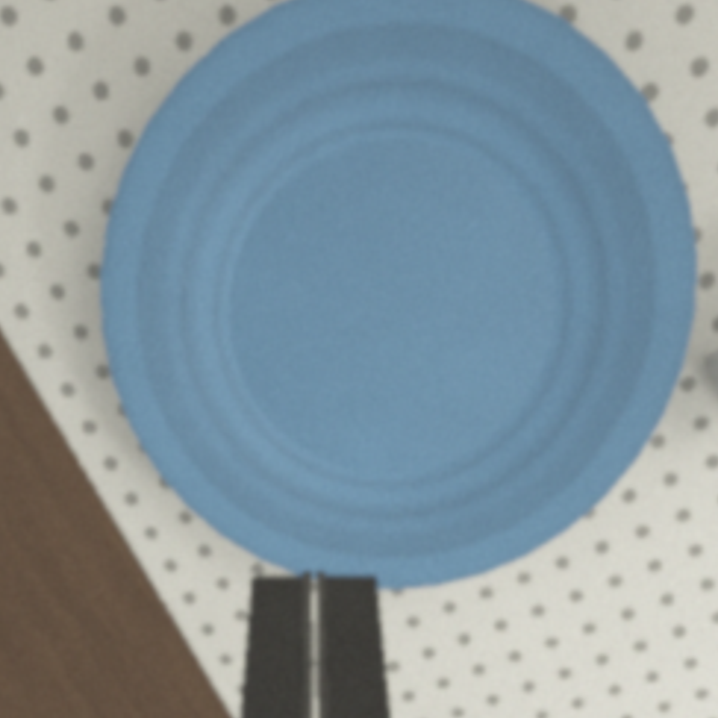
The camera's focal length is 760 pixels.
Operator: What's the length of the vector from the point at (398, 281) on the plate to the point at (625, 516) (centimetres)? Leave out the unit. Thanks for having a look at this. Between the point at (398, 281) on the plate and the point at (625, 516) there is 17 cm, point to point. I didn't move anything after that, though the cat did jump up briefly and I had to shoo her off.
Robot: 17
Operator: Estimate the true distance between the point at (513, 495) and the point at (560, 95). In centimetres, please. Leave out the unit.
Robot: 17.8
